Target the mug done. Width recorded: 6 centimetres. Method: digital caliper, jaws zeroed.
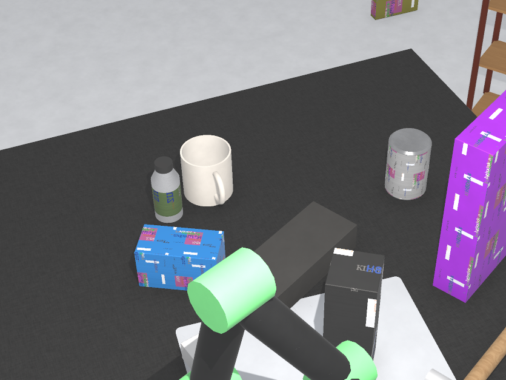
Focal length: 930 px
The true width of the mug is 6 centimetres.
